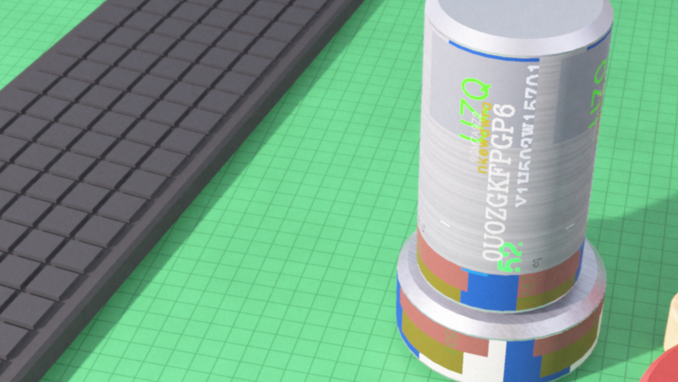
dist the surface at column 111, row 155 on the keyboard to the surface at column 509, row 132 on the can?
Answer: From the surface at column 111, row 155 on the keyboard to the surface at column 509, row 132 on the can it is 24.1 cm.
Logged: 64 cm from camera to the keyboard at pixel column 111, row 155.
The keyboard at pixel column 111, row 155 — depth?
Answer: The keyboard at pixel column 111, row 155 has a depth from the camera of 64 cm.
